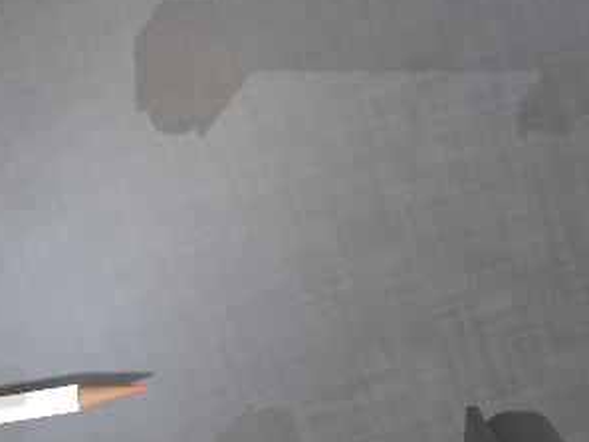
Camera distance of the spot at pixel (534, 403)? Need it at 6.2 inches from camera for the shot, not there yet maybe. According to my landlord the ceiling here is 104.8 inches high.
9.3 inches
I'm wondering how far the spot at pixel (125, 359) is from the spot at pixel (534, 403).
5.1 inches
